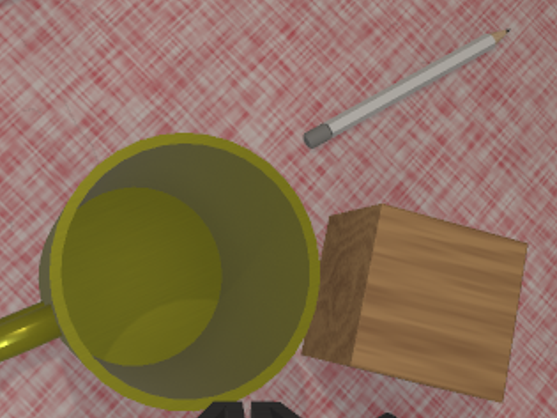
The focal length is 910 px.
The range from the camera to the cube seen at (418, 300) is 32.5 centimeters.
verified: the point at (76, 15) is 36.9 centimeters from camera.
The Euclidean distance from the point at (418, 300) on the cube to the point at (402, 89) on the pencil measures 10.5 centimeters.
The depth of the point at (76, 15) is 36.9 centimeters.
